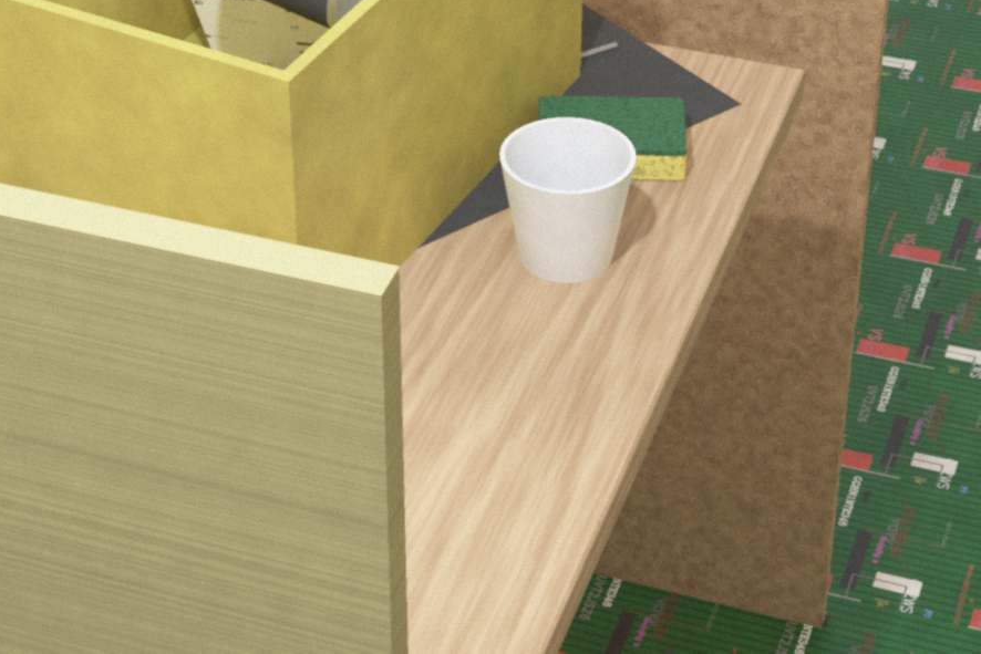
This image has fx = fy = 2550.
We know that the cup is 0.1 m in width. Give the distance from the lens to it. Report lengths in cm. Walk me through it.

True span = 10.0 cm (as stated)
Opposite edges: (511, 209), (628, 188)
Span in pixels = √((628 − 511)² + (209 − 188)²) = 119 px
Depth = focal length × true span / span in pixels = 2550 × 10.0 / 119 = 214.3 cm
